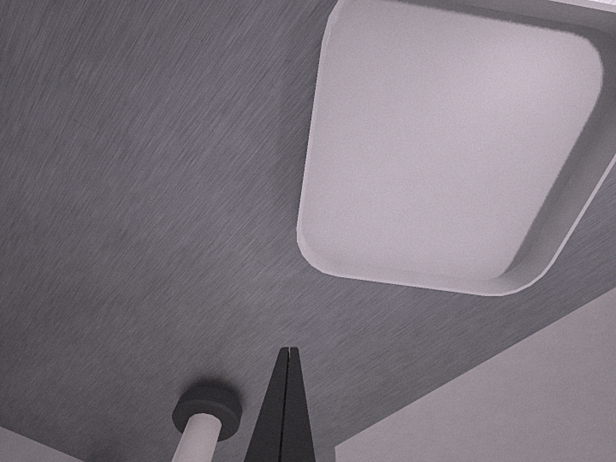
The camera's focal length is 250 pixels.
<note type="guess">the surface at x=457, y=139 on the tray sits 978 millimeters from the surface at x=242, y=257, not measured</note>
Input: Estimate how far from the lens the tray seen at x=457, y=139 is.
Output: 210 millimeters
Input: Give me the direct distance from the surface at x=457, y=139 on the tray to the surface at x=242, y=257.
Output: 221 millimeters
